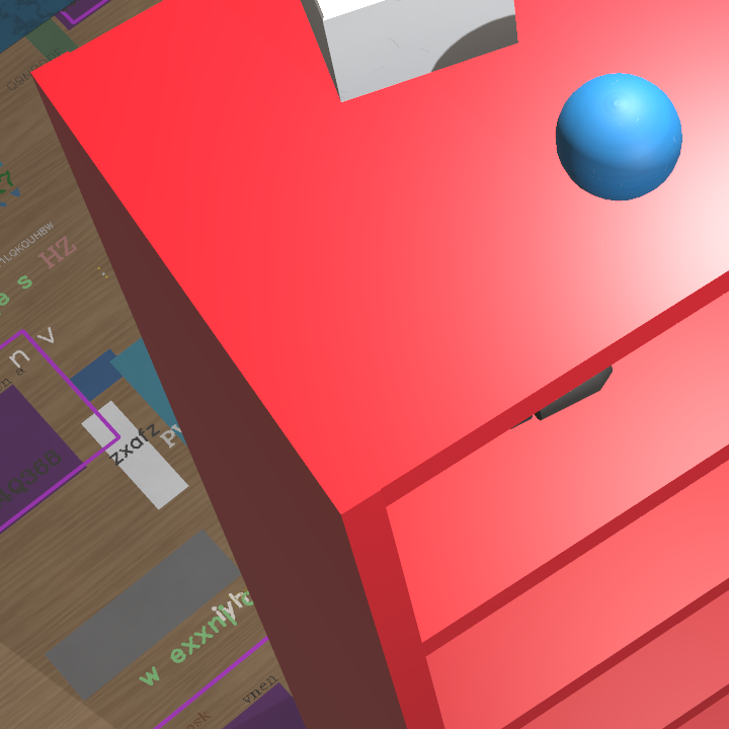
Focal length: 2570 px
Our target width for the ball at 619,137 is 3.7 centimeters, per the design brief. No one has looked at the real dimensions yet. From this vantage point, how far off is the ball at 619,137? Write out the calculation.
True size ≈ 3.9 cm
Opposite edges: (573, 92), (663, 181)
Apparent size = √((663 - 573)² + (181 - 92)²) = 127 px
Distance from the camera = focal length × true size / apparent size = 2570 × 3.9 / 127 = 78.9 cm
